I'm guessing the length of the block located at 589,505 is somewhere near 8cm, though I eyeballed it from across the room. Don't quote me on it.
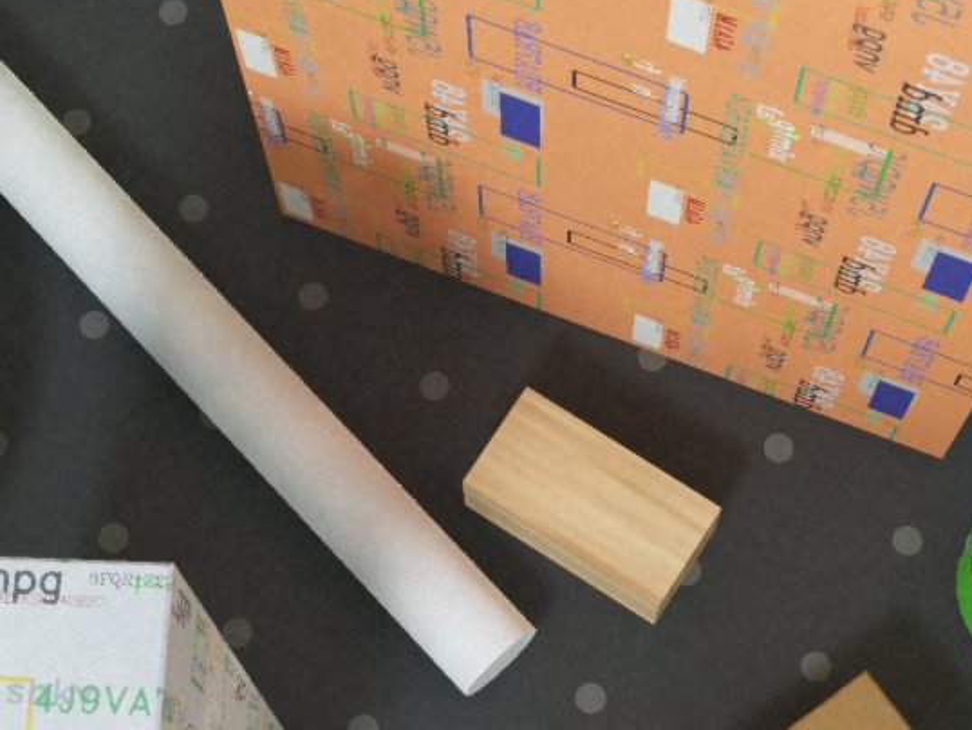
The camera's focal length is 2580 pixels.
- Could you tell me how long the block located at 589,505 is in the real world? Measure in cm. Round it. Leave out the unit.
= 6
